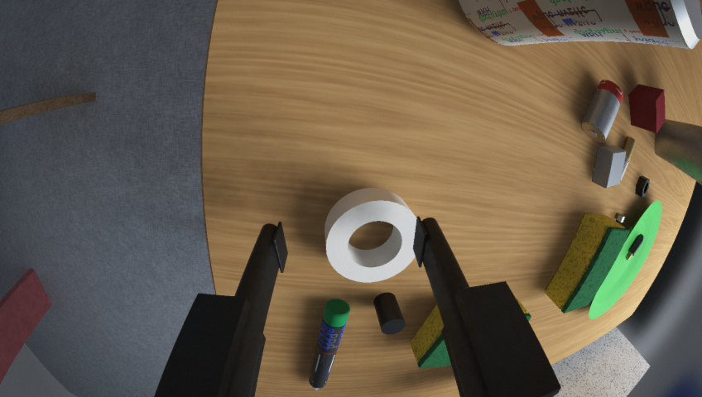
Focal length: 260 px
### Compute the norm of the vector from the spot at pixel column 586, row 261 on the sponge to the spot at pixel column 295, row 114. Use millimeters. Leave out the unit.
293

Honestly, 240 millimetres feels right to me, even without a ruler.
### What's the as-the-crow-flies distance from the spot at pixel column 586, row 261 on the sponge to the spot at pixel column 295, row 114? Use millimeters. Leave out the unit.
293

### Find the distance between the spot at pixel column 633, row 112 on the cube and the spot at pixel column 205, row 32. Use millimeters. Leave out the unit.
967

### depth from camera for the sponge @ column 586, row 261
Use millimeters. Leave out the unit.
184

